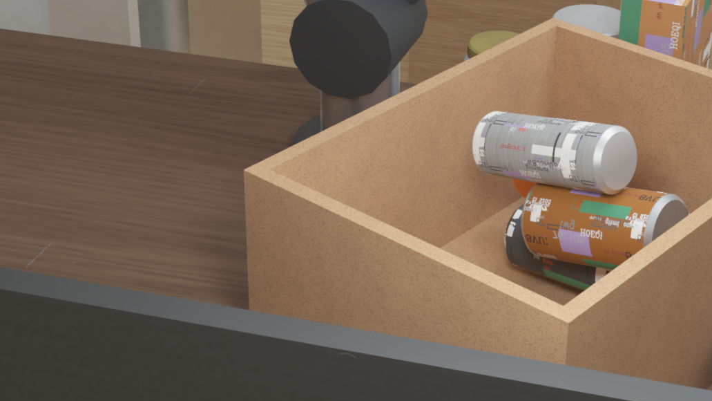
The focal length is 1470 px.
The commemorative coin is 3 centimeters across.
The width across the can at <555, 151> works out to 5.1 centimeters.
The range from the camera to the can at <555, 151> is 114 centimeters.
